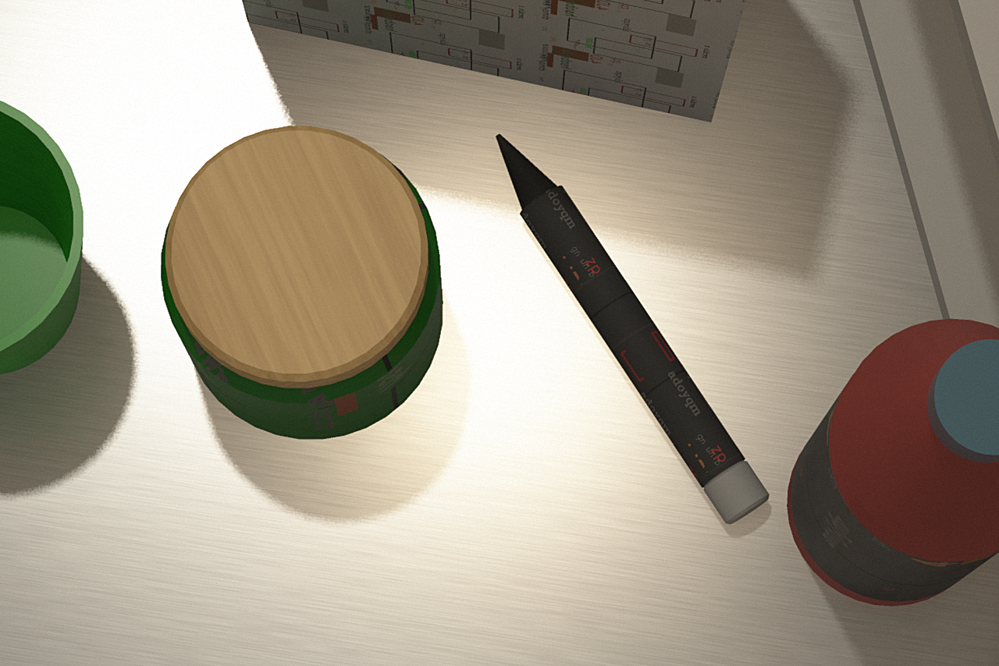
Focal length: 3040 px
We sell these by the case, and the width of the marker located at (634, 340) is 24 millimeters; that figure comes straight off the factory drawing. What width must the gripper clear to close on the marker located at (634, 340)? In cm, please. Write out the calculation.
Real size = 2.4 cm (as stated)
No estimate is needed, so the answer is 2.4 cm.
